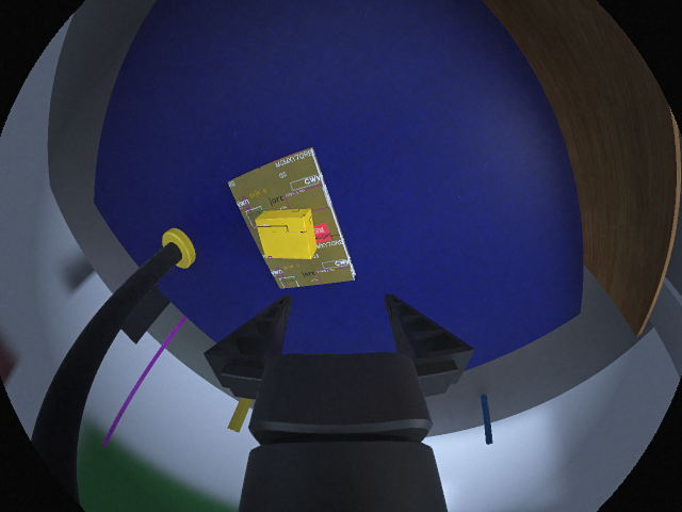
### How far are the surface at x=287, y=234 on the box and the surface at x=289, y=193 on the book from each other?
53 millimetres

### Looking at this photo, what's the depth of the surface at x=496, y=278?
304 millimetres

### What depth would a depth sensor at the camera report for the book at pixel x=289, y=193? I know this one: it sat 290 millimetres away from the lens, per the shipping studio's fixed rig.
290 millimetres

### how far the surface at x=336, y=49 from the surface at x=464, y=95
160 millimetres

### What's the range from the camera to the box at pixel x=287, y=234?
289 millimetres

